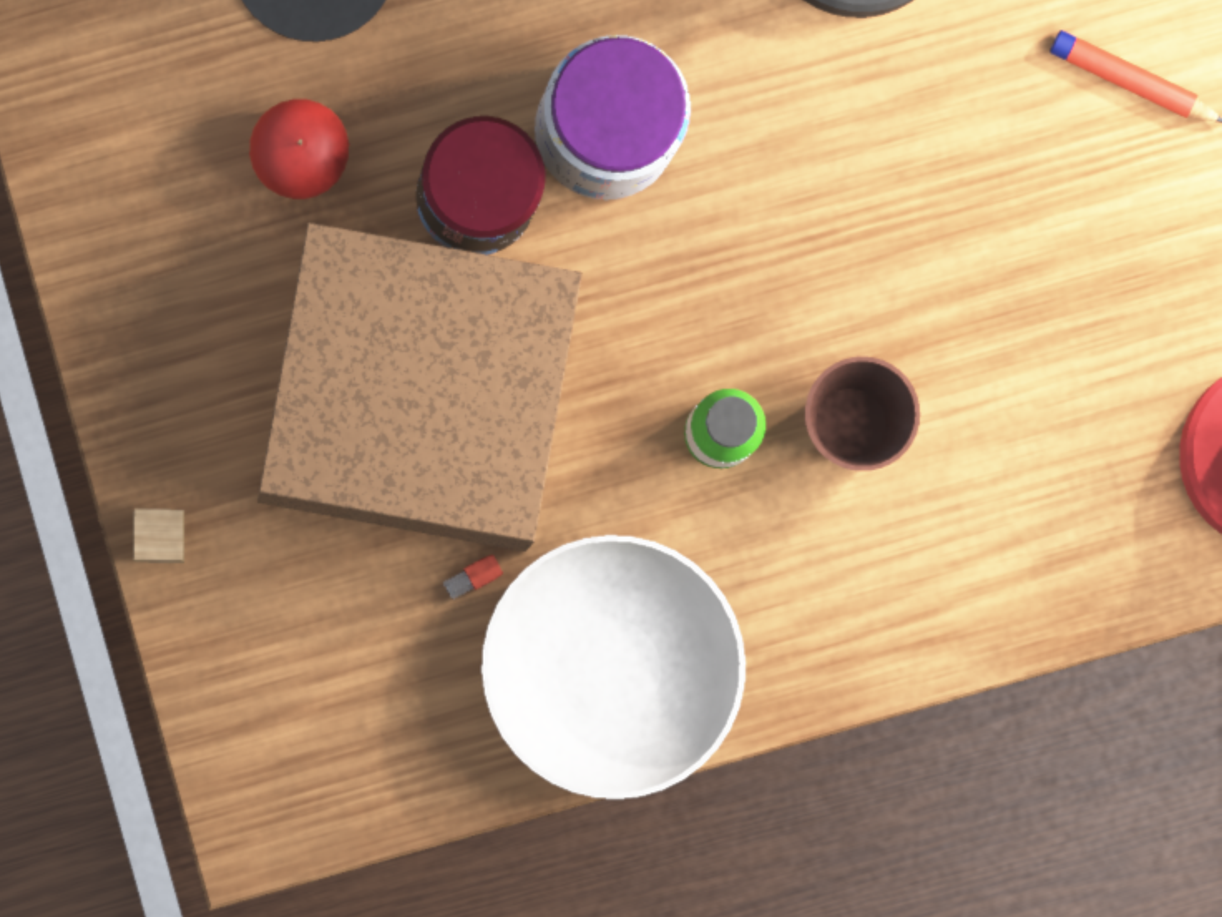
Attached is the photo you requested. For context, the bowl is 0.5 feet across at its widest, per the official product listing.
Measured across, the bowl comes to 0.5 feet.
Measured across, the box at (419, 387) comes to 0.5 feet.
